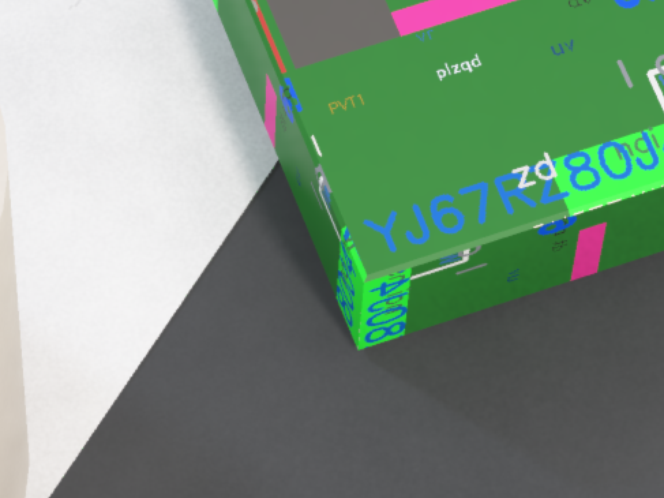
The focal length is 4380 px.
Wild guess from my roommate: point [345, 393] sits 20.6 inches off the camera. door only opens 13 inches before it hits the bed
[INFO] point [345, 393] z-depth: 28.7 inches
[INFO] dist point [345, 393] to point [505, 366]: 1.1 inches
